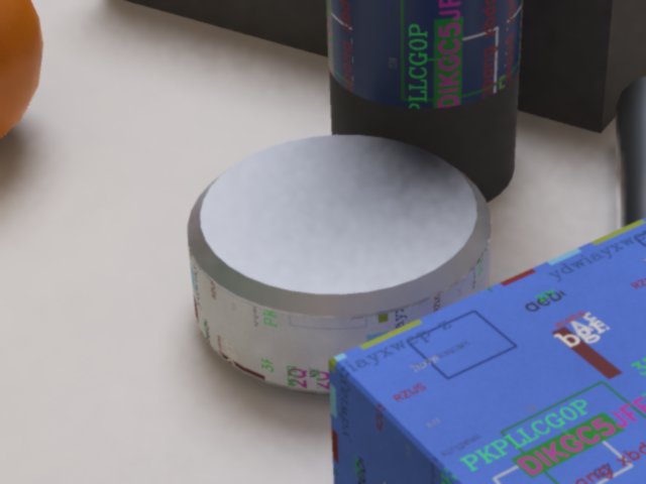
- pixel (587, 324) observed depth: 31.9 cm.
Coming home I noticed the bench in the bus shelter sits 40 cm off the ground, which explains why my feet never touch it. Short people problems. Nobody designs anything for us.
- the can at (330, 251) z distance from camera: 40.6 cm.
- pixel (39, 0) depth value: 60.7 cm.
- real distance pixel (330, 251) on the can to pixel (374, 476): 10.2 cm.
